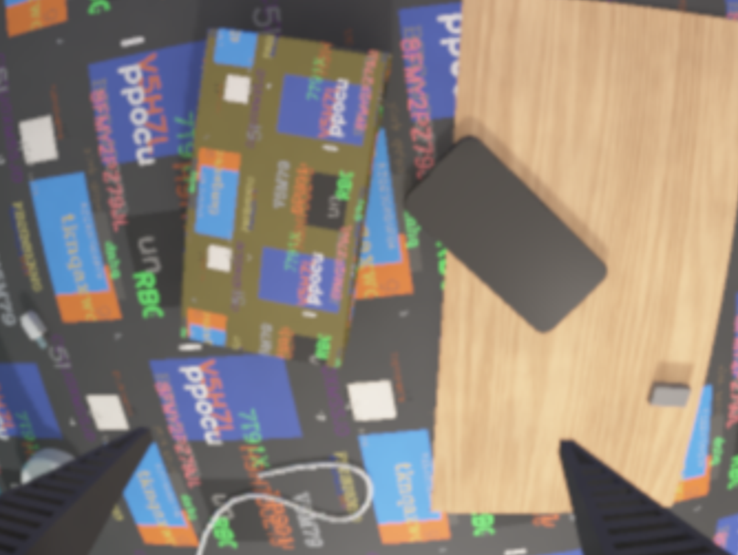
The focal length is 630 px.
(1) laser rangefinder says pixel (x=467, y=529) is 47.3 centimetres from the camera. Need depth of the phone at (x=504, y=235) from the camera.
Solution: About 38.5 centimetres.
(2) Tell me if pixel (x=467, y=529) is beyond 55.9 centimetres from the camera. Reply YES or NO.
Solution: NO.
